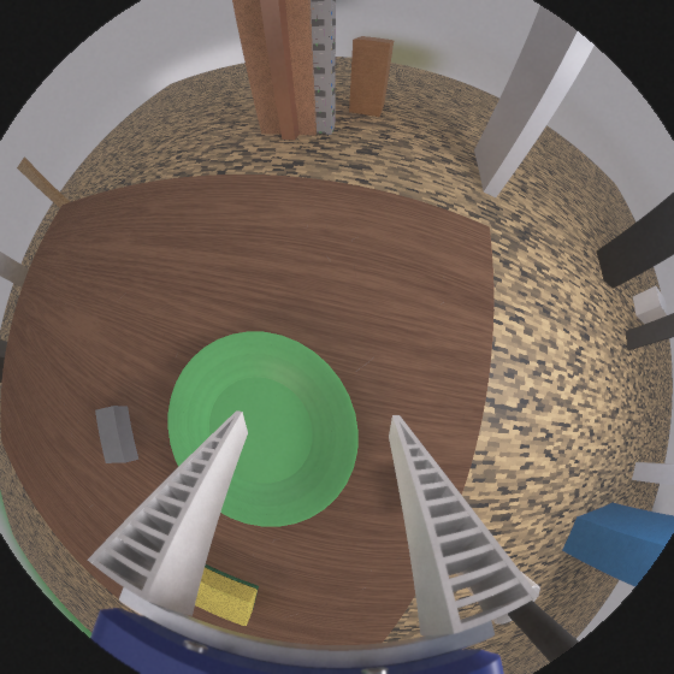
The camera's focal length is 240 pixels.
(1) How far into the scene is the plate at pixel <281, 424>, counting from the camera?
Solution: Along the camera's viewing axis, the plate at pixel <281, 424> is 20.7cm out.
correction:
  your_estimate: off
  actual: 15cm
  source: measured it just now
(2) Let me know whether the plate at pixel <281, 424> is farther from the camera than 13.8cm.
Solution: yes
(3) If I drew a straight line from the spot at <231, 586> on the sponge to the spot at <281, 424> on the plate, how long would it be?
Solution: Measured point to point, the spot at <231, 586> on the sponge and the spot at <281, 424> on the plate are 15.6cm apart.
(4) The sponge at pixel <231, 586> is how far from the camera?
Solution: Relative to the camera, the sponge at pixel <231, 586> sits at a depth of 10.5cm.
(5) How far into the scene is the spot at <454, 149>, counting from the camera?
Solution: The spot at <454, 149> is at a depth of 86.4cm.
